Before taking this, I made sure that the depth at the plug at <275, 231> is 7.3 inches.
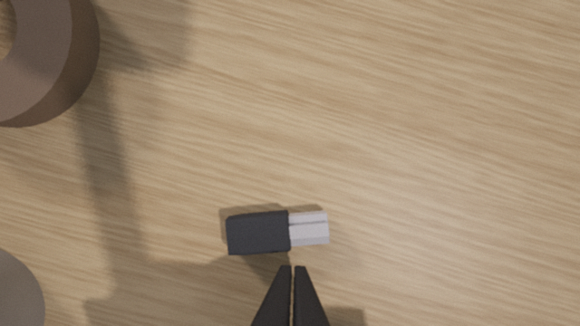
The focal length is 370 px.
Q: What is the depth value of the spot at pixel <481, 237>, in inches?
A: 7.9 inches
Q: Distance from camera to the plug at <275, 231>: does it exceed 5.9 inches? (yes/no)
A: yes
